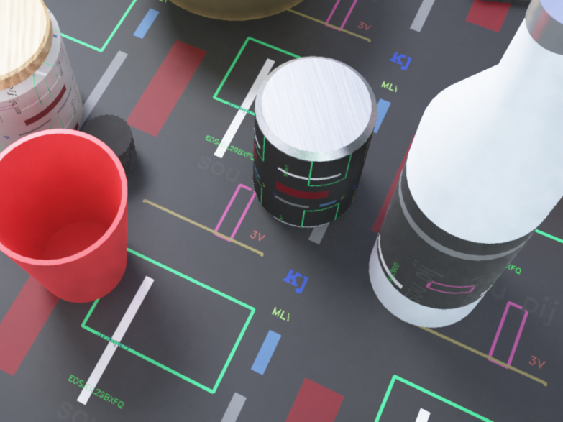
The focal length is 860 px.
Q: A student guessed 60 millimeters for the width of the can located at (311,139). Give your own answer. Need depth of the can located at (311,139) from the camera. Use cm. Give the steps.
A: Actual size ≈ 7.1 cm
Endpoints: (253, 140), (368, 144)
Apparent size = √((368 − 253)² + (144 − 140)²) = 115 px
Depth = focal length × actual size ÷ apparent size = 860 × 7.1 ÷ 115 = 53.1 cm
